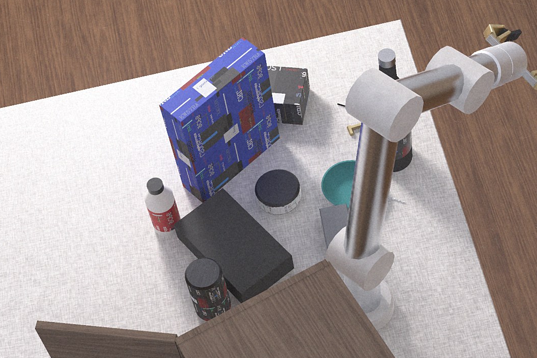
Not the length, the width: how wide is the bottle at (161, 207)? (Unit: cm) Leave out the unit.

5

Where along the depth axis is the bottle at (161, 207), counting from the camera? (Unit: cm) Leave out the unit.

242

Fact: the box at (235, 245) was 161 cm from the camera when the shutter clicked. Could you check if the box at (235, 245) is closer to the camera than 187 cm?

yes

